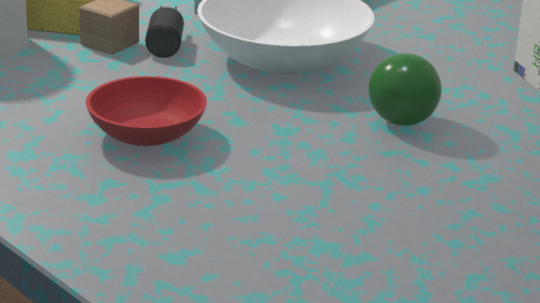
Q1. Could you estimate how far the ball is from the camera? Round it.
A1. 80 centimeters

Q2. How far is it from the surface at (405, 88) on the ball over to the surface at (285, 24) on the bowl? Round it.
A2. 20 centimeters

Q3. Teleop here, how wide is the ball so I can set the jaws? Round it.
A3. 5 centimeters

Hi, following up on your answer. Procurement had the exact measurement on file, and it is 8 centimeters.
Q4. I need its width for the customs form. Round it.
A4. 8 centimeters

